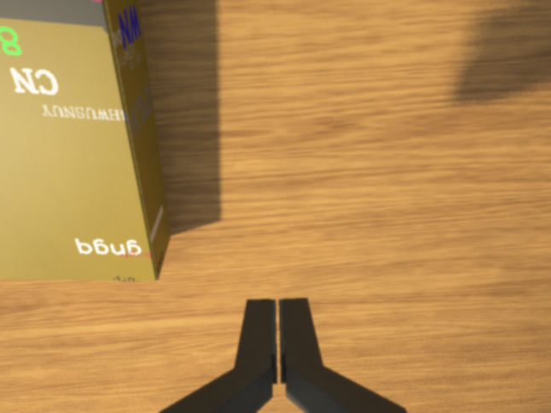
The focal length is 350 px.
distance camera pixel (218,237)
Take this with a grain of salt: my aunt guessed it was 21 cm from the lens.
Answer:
20.1 cm
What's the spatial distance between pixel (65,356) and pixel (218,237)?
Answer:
17.9 cm
